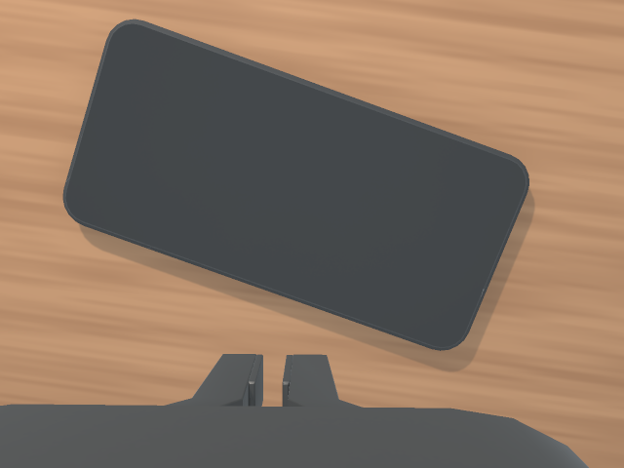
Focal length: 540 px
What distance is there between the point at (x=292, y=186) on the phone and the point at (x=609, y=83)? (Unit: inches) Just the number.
4.7
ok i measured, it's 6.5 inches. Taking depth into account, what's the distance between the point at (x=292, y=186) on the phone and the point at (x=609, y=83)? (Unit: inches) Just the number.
6.5
